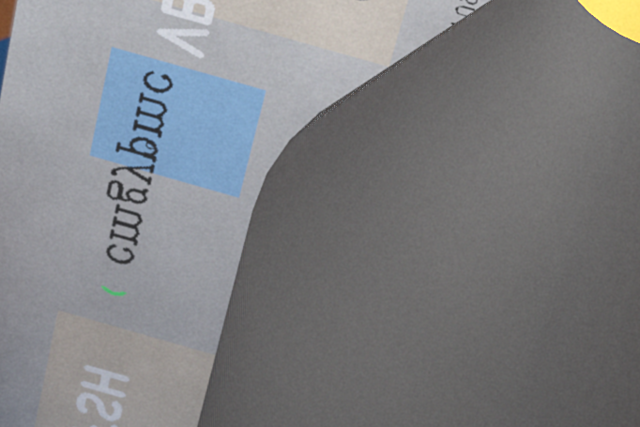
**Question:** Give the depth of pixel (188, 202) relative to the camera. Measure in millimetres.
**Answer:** 696 mm

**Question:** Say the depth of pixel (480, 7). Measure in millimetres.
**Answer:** 475 mm

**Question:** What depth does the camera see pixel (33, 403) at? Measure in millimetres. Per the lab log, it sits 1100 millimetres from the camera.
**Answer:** 1100 mm

